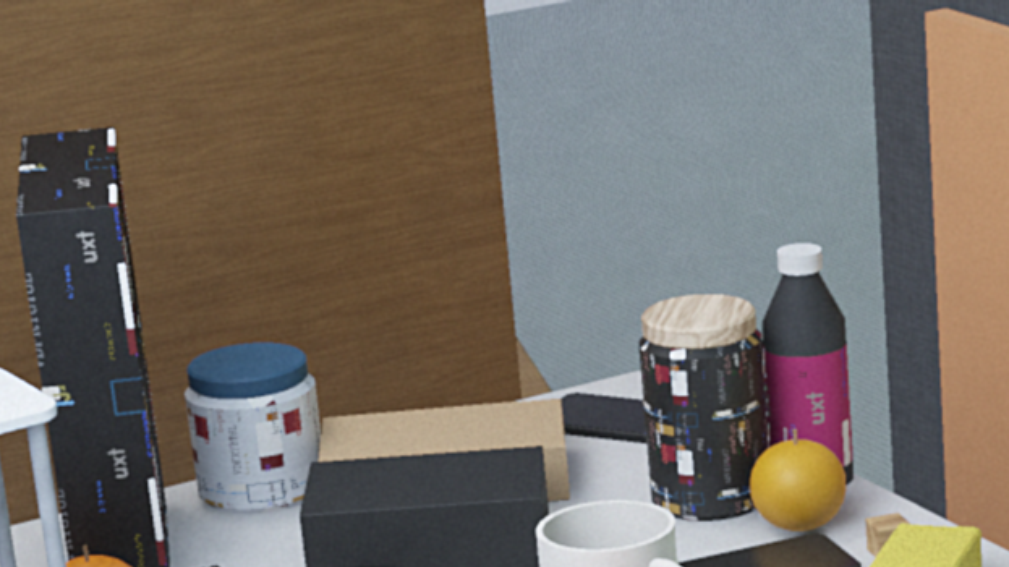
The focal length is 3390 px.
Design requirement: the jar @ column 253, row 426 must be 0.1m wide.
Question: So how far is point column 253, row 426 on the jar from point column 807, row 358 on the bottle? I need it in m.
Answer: 0.38

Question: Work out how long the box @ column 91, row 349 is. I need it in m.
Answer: 0.29

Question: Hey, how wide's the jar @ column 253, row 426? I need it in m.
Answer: 0.09

